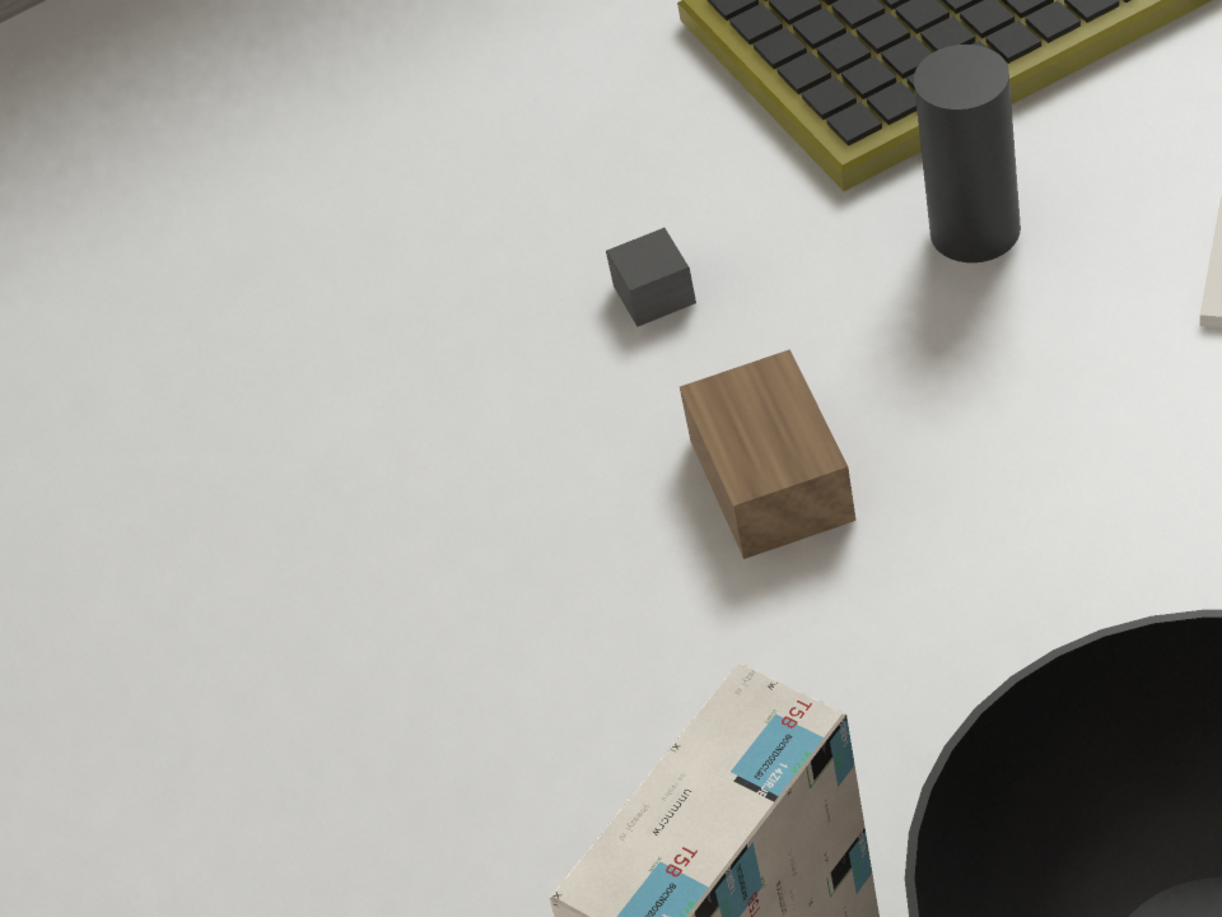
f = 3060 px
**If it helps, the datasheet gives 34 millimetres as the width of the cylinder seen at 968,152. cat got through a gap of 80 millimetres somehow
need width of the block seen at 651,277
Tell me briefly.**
28 millimetres

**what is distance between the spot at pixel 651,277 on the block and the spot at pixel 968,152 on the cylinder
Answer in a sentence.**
It comes to 129 millimetres.

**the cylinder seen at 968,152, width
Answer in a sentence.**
It's 34 millimetres, as stated.

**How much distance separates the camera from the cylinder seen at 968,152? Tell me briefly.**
1118 millimetres from the camera.

